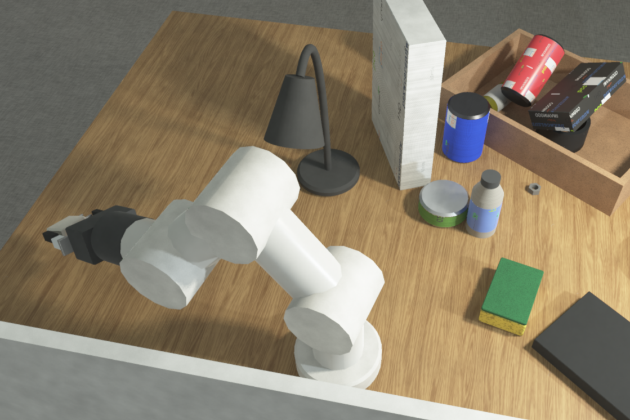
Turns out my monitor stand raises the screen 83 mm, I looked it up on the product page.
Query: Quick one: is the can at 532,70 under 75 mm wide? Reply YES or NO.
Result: YES
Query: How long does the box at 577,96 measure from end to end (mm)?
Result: 190 mm
